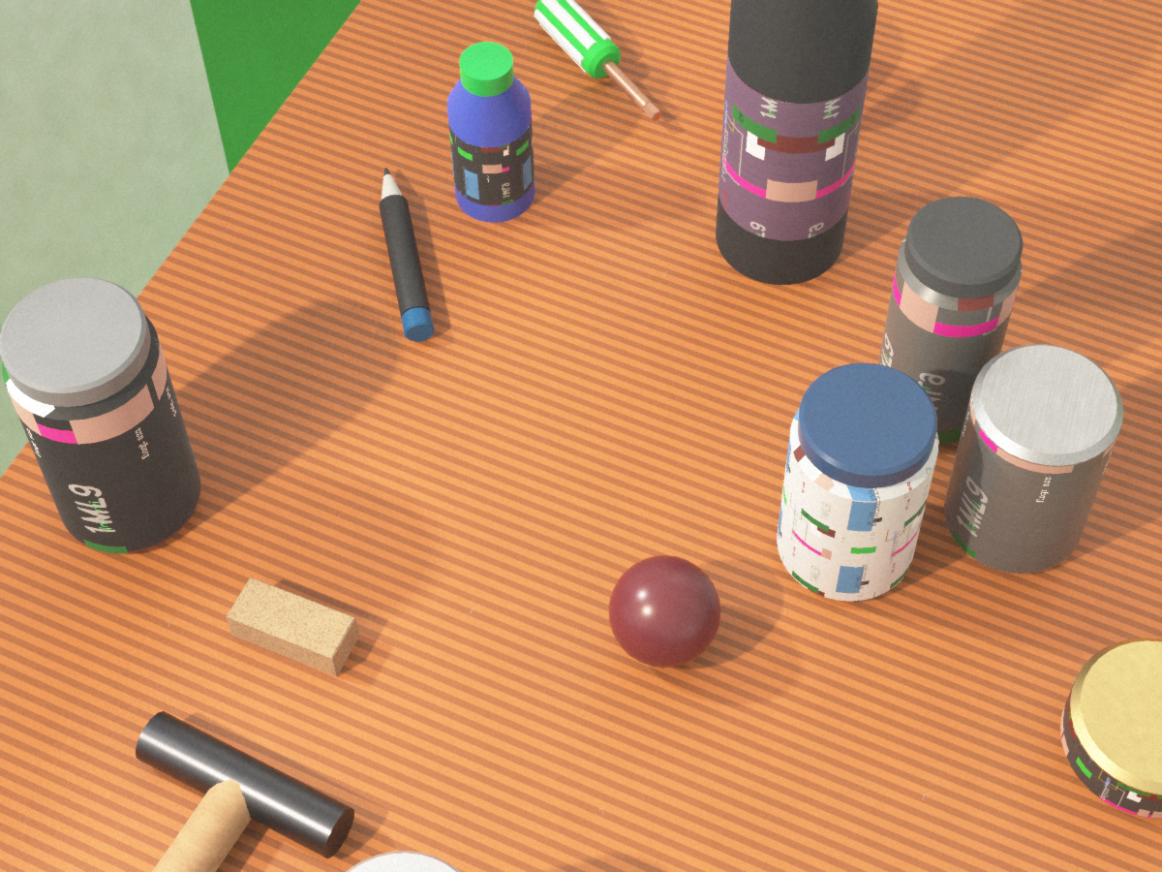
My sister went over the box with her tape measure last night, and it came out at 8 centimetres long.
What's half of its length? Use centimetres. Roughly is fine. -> 4 centimetres
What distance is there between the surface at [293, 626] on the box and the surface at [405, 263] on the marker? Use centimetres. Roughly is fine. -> 30 centimetres
